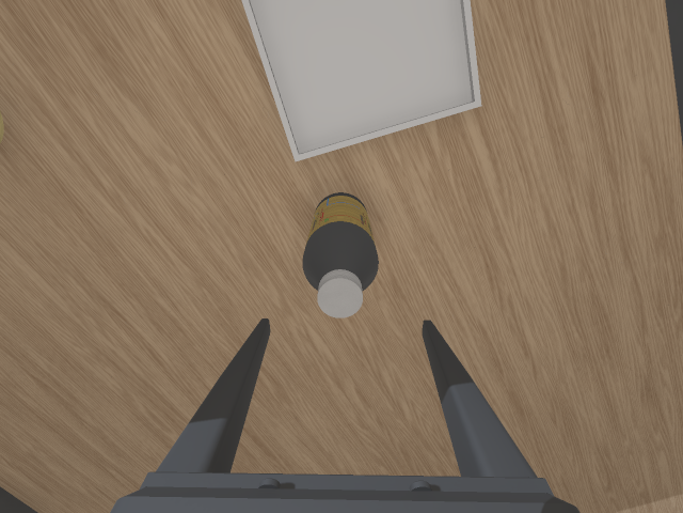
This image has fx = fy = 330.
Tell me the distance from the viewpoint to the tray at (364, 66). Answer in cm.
31.6 cm

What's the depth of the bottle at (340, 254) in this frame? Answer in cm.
23.9 cm

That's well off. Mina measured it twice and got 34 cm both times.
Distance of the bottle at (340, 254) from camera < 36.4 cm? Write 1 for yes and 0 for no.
1

